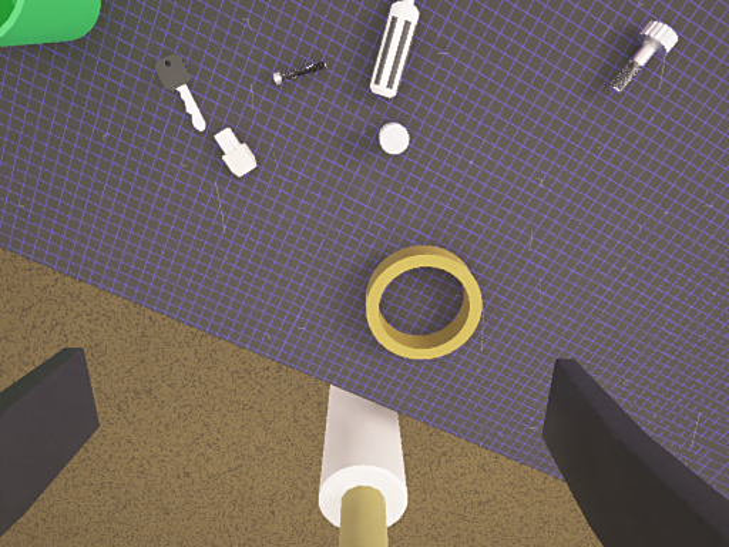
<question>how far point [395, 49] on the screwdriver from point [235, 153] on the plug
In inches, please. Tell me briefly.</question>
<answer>About 5.4in, straight-line.</answer>
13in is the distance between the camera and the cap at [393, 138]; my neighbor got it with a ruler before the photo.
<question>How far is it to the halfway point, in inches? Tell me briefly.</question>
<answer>Going by the figure you gave, it's 6.5in.</answer>
